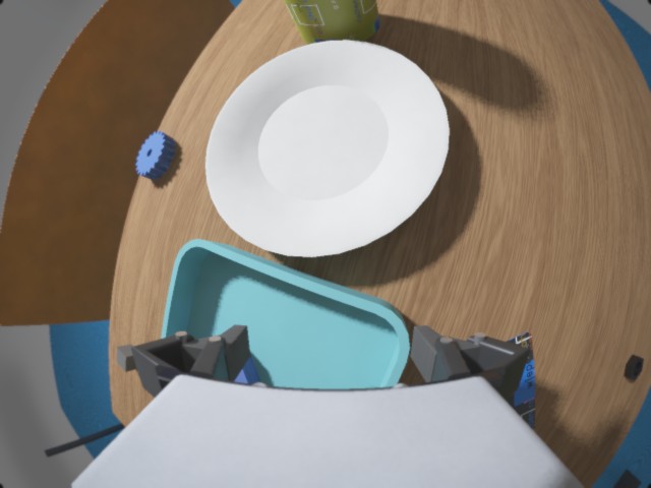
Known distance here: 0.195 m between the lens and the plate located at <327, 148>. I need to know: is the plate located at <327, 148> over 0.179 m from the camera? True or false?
True
